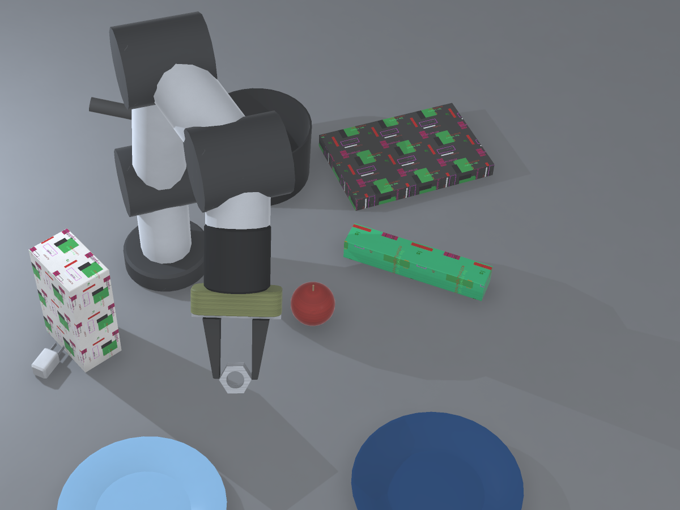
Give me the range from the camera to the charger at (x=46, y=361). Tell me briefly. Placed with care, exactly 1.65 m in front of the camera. Depth: 1.65 m.
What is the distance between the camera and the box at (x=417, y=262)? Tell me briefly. Depth: 1.77 m.
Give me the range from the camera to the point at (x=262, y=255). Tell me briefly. It's 1.36 m away.
